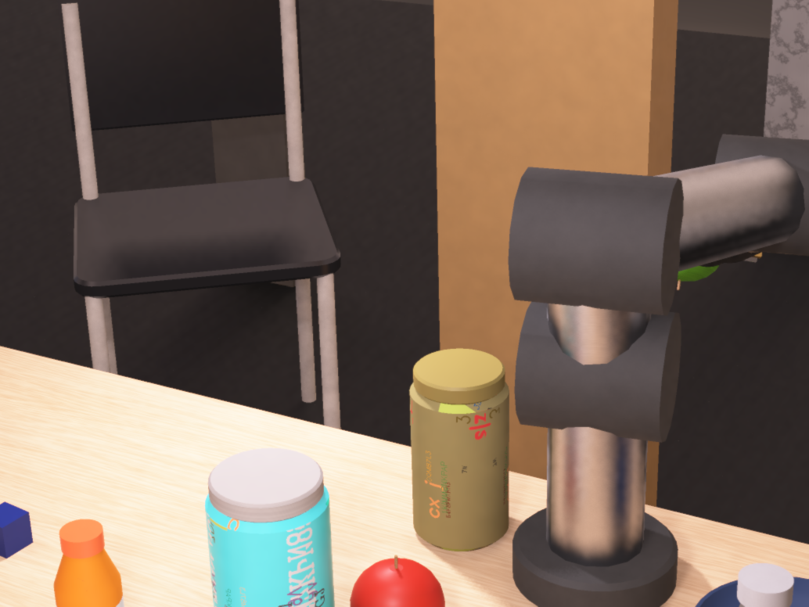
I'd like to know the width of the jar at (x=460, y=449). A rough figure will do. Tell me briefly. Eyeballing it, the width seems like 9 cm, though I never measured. I'd say 8 cm.
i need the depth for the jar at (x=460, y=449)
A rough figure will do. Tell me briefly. I'd say 129 cm.
